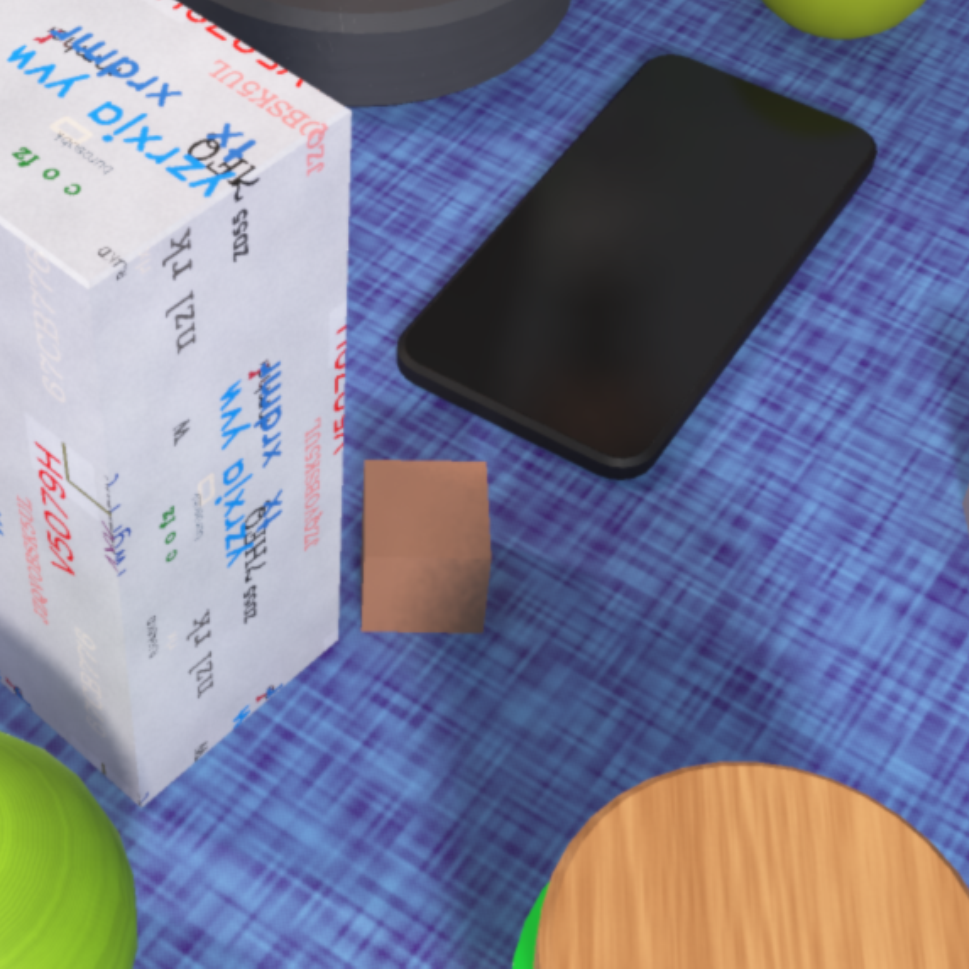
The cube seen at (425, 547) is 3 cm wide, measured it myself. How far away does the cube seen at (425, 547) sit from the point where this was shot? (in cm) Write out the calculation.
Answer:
Physical span ≈ 3.0 cm (your figure)
Opposite edges: (362, 547), (489, 547)
Span in the image = 489 − 362 = 127 px
Focal length ≈ 2110 px
Distance from the camera = focal length × physical span / span in the image = 2110 × 3.0 / 127 = 49.8 cm
